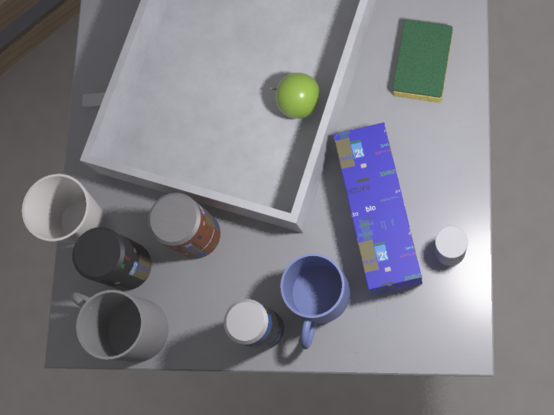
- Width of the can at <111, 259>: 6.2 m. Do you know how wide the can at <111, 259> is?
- About 6.2 cm, going by the photo. Is 6.2 m a typo?
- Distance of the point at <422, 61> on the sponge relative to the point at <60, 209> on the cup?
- ~53.3 cm
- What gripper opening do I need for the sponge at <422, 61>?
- Maybe 6.8 cm.
